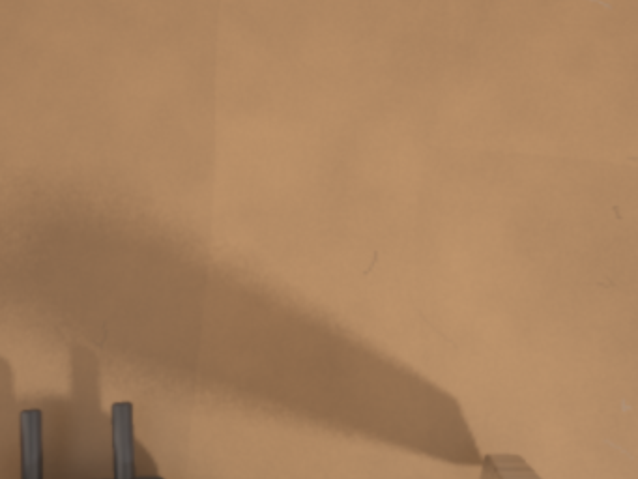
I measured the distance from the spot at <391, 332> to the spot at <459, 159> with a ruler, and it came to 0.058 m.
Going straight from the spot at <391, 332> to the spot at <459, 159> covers 0.058 m.
